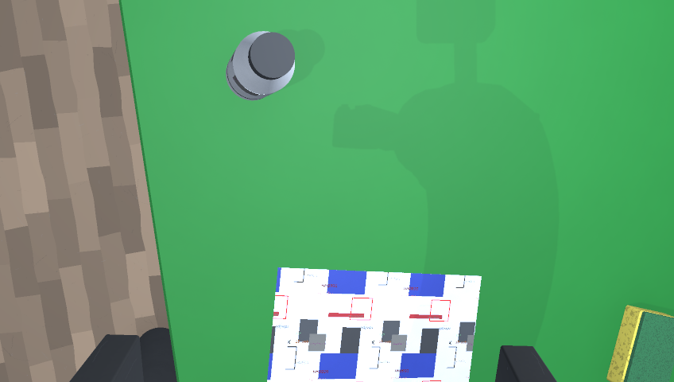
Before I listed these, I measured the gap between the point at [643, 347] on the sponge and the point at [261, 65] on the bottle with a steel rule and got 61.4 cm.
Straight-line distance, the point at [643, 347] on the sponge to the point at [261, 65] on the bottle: 61.4 cm.
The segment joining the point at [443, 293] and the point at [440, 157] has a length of 16.5 cm.
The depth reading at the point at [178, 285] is 58.7 cm.
